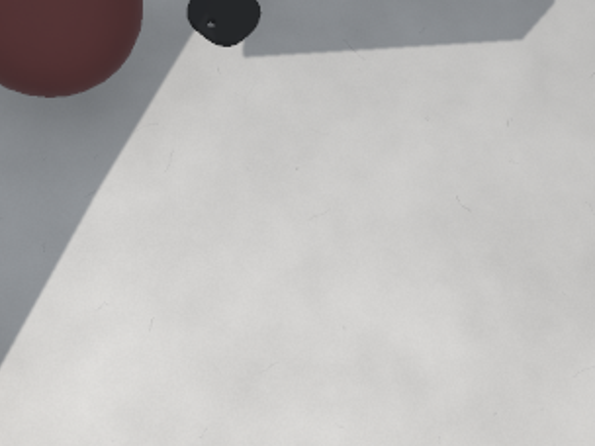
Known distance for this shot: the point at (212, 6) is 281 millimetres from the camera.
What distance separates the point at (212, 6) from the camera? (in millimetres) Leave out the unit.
281
